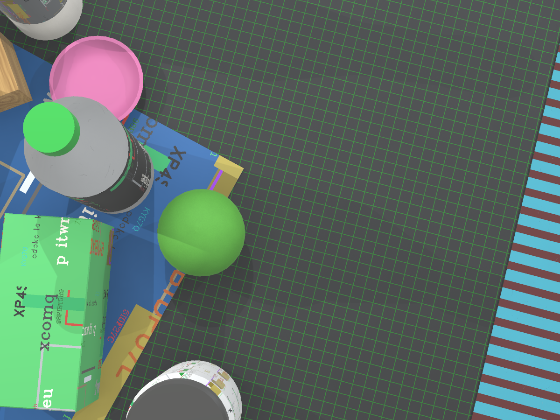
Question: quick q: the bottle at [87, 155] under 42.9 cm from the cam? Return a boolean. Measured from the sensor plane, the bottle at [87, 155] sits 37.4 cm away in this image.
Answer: true

